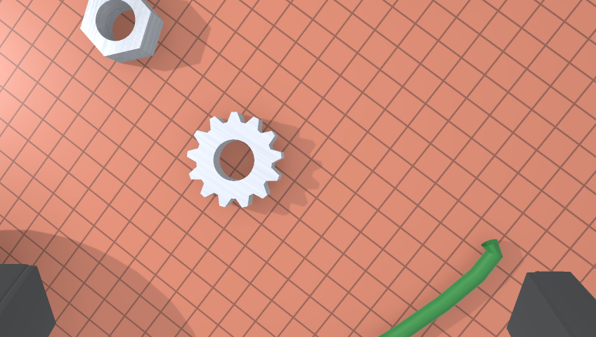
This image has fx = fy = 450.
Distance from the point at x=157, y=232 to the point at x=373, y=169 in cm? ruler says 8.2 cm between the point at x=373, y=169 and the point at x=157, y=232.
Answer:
8.2 cm
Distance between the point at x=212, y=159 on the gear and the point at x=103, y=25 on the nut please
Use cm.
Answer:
6.1 cm
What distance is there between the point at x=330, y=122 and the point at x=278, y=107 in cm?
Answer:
1.9 cm
